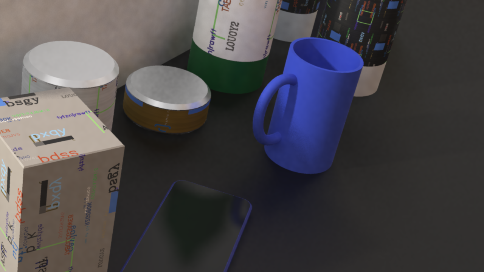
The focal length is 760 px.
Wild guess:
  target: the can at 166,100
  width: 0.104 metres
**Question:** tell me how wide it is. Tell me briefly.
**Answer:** roughly 0.083 metres

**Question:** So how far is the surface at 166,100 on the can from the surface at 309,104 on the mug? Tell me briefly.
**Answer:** 0.137 metres or so.

